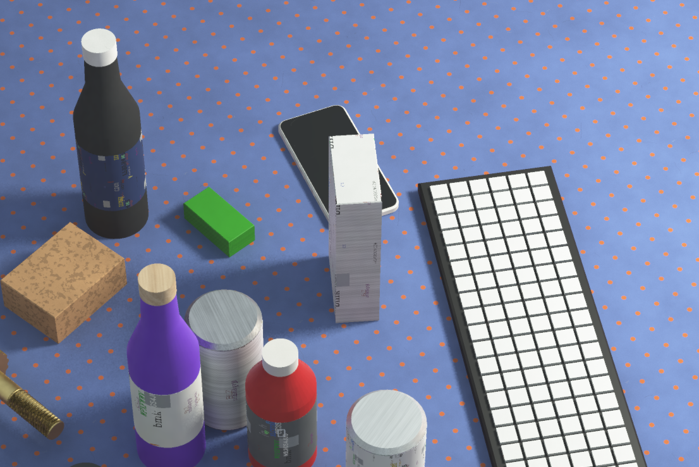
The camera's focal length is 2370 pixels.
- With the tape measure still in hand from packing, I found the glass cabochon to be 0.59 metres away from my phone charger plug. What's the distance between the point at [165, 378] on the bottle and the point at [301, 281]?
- about 0.28 metres
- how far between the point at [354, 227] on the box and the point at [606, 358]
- about 0.26 metres
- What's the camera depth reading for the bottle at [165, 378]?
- about 1.94 metres
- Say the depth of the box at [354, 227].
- about 2.05 metres
